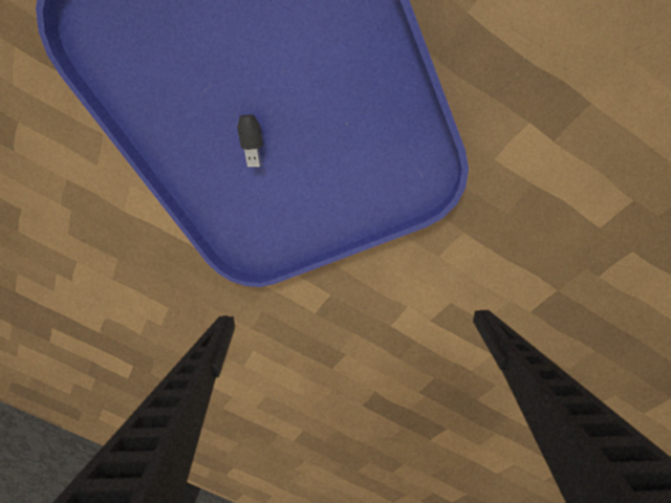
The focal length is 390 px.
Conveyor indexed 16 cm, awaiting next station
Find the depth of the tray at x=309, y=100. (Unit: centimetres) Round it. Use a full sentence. The tray at x=309, y=100 has a depth from the camera of 23 cm.
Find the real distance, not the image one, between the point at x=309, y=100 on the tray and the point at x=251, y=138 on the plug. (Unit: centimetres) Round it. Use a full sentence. A string stretched from the point at x=309, y=100 on the tray to the point at x=251, y=138 on the plug would measure 4 cm.
